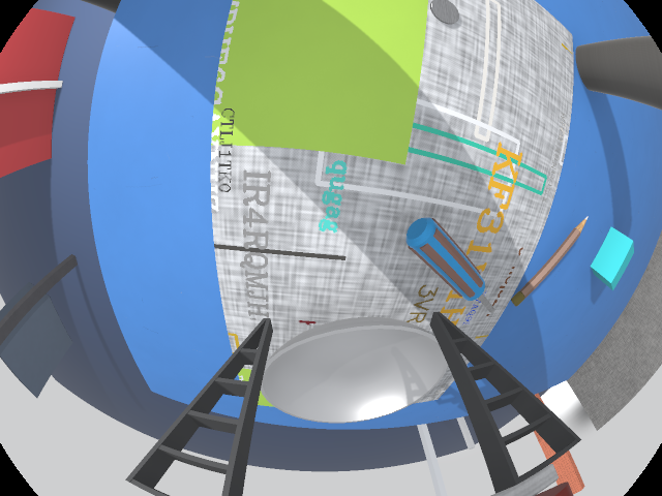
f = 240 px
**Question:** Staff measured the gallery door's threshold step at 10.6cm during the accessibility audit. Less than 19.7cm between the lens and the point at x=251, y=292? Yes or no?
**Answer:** yes

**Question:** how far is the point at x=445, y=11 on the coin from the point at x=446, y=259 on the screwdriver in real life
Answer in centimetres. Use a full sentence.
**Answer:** In the real scene, the point at x=446, y=259 on the screwdriver and the point at x=445, y=11 on the coin are separated by 15.6cm, point to point.

